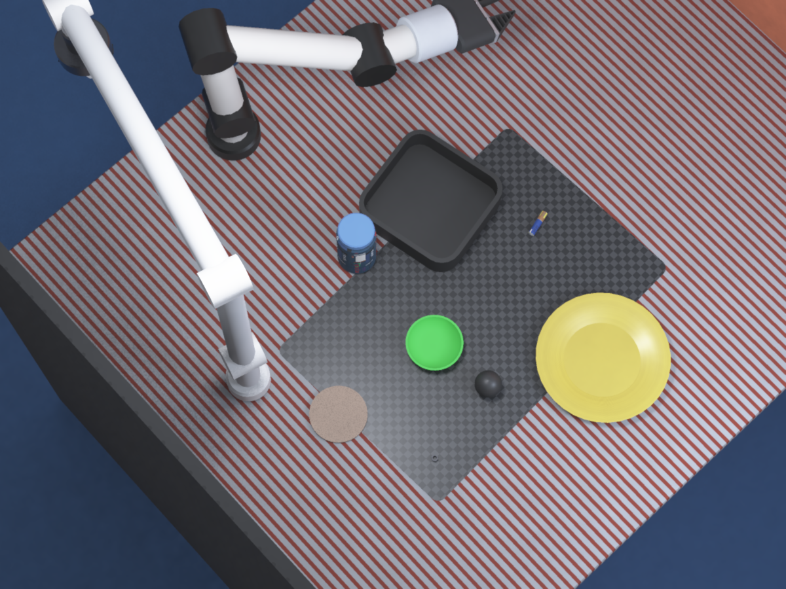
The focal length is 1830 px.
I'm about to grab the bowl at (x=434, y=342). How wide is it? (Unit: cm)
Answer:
9
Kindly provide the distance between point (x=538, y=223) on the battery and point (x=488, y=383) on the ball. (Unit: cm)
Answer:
29
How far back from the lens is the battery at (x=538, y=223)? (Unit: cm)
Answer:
296
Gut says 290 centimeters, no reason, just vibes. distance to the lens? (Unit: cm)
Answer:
296
